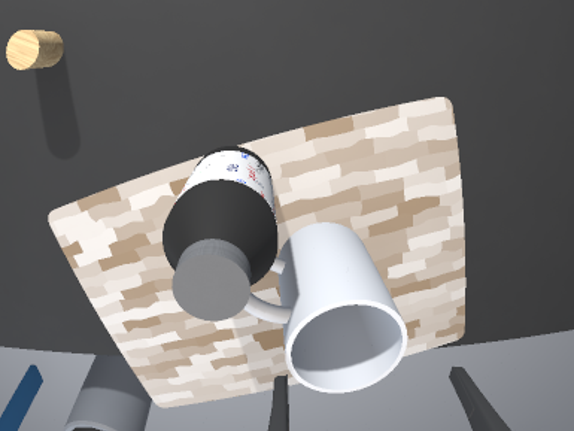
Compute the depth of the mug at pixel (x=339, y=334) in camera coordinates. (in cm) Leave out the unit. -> 25.8
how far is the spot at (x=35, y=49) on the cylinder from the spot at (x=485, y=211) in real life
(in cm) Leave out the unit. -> 33.4
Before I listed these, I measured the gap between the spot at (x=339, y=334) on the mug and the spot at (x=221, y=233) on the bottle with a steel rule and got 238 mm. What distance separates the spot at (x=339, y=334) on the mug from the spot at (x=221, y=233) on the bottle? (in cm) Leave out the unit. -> 23.8
